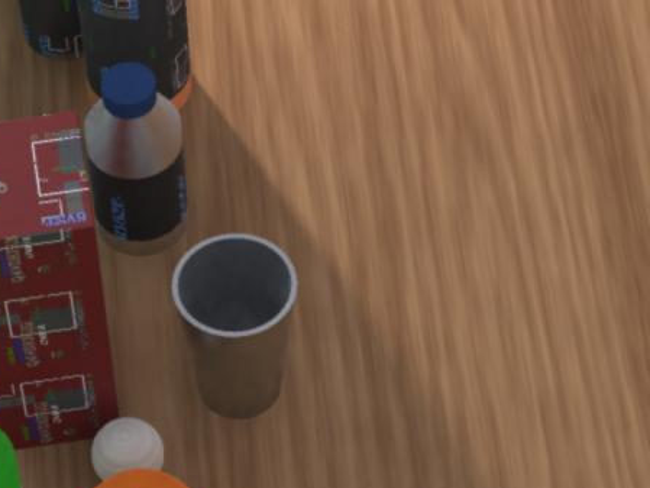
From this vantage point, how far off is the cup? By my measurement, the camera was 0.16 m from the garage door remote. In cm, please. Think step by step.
Physical size ≈ 5.8 cm
Endpoints: (181, 326), (290, 326)
Size in pixels = 290 - 181 = 109 px
Focal length ≈ 2570 px
Distance = focal length · physical size / size in pixels = 2570 · 5.8 / 109 = 136.8 cm
